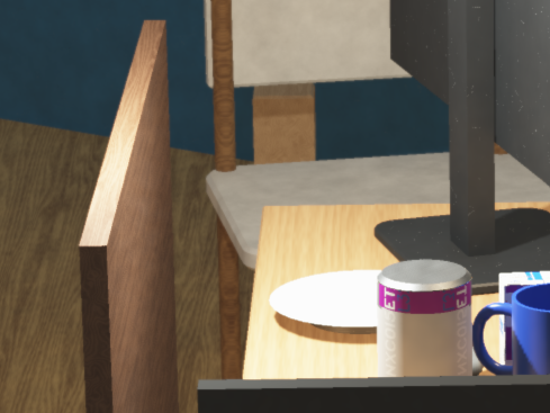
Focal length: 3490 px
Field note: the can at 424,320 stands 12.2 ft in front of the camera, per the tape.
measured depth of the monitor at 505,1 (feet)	13.7
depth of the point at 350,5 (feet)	21.3
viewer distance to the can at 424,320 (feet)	12.2
